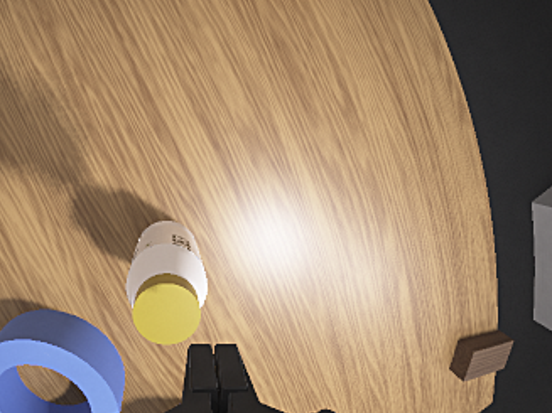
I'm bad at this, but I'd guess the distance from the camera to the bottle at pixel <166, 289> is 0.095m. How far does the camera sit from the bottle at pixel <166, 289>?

about 0.146m

